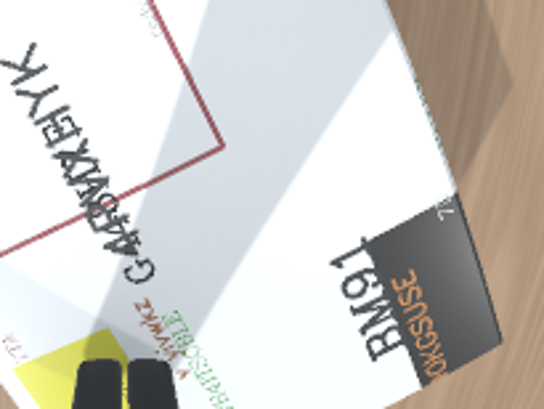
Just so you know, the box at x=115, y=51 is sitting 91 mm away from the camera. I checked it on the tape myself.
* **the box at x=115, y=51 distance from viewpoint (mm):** 91
